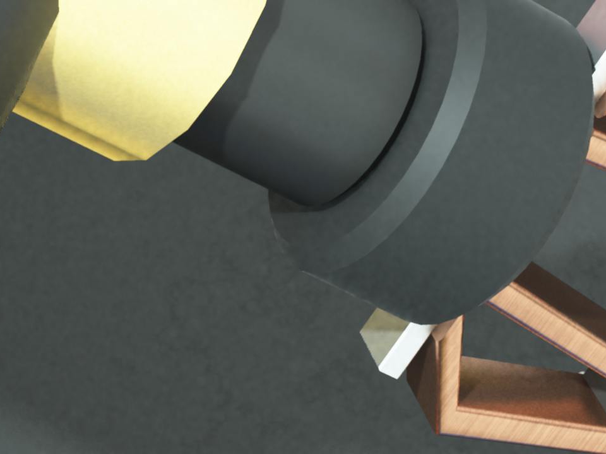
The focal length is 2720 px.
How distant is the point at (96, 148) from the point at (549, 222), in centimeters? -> 9.6 cm
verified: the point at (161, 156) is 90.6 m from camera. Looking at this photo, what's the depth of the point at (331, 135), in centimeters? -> 56.2 cm
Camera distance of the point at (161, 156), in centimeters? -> It looks closer to 90.6 cm, so I'd double-check that 90.6 m.
